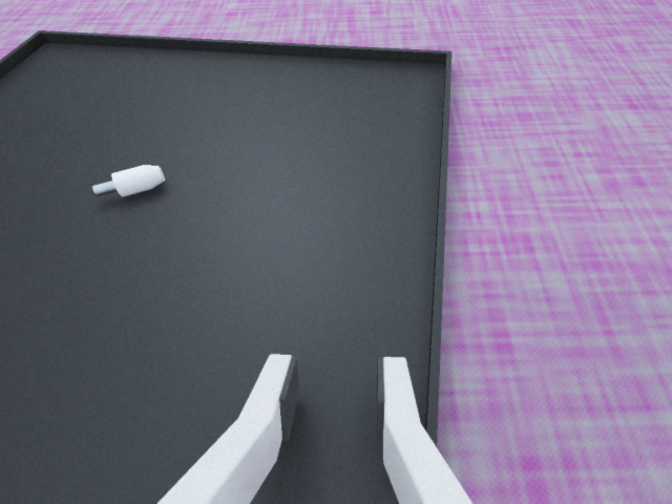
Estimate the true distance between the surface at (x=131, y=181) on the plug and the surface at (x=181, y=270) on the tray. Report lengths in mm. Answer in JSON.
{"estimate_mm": 57}
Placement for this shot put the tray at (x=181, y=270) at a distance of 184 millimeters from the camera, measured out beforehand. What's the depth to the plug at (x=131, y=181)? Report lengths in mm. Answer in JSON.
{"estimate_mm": 207}
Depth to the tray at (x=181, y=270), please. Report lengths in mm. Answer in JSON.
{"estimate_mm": 184}
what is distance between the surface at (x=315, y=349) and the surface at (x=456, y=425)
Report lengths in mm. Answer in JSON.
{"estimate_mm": 55}
